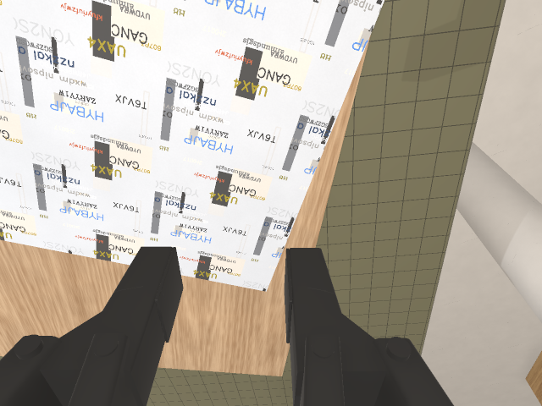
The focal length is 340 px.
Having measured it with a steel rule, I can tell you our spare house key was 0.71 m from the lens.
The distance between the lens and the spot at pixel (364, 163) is 0.2 m.
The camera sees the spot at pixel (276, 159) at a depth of 0.19 m.
